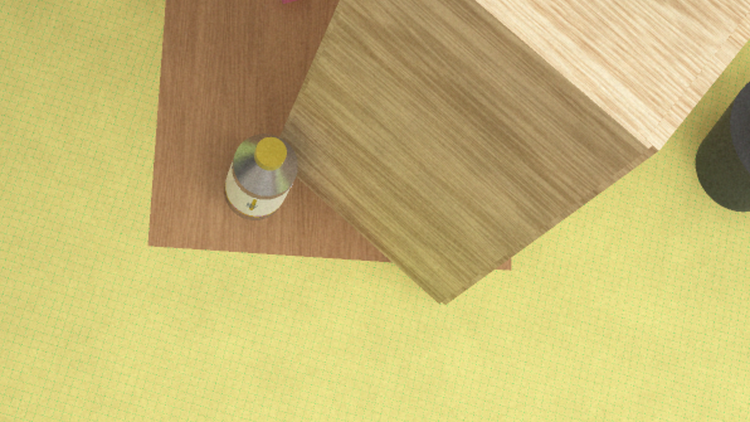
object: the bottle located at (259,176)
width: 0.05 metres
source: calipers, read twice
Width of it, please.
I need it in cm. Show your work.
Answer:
True span = 5.0 cm (as stated)
Answer: 5.0 cm
